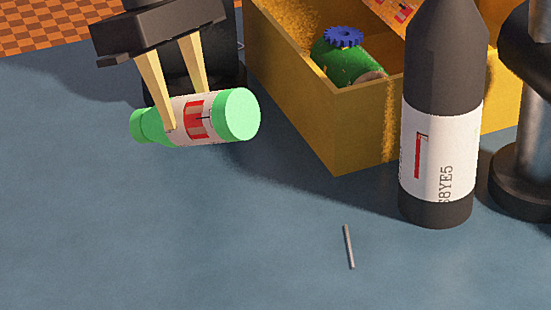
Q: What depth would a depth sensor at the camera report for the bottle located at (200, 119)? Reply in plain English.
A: The bottle located at (200, 119) sits 81 centimetres from the camera.
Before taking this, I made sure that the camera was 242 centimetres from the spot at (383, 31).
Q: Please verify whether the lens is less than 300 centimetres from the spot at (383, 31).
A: yes
